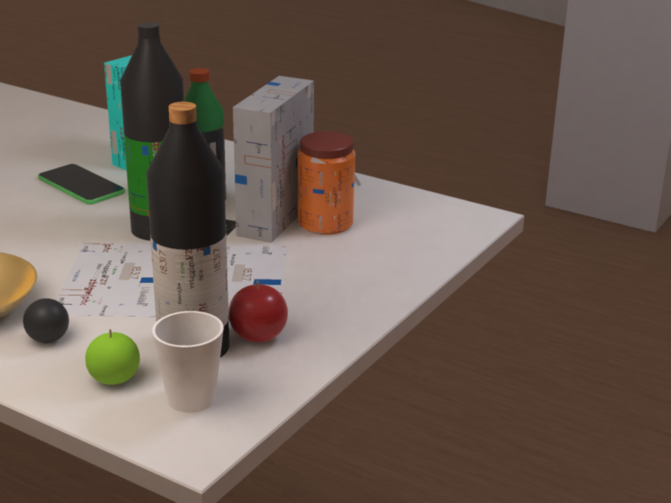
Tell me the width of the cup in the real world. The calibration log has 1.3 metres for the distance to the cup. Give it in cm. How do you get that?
Depth ≈ 130.0 cm (as stated)
Edge pixels: (158, 358), (218, 364)
Apparent size = √((218 - 158)² + (364 - 358)²) = 60 px
Focal length ≈ 1100 px
Real size = depth × apparent size / focal length = 130.0 × 60 / 1100 = 7.1 cm
